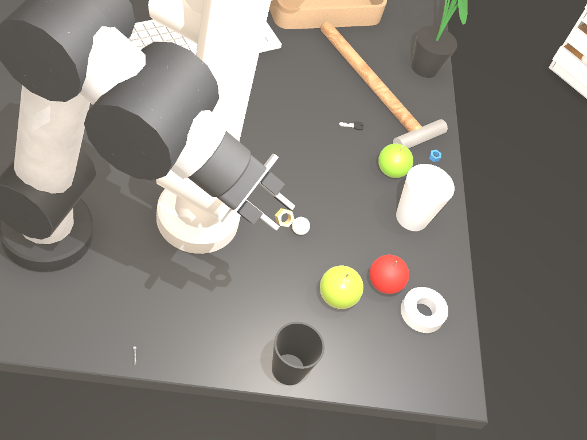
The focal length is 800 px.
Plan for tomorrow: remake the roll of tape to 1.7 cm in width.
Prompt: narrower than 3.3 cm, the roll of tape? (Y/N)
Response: N

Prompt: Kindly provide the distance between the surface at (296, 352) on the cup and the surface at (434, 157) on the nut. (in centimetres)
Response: ~48.5 cm

